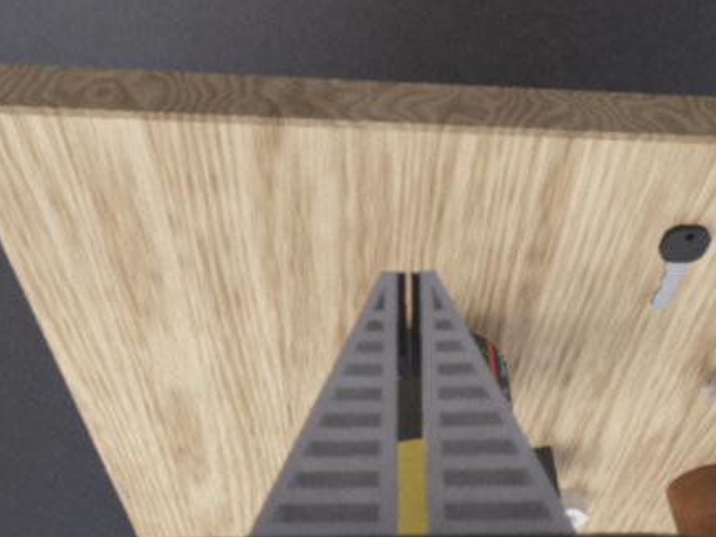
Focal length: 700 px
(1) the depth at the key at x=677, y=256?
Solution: 27.1 centimetres
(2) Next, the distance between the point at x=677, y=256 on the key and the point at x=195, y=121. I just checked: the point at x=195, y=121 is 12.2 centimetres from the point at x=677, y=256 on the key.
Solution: 12.2 centimetres
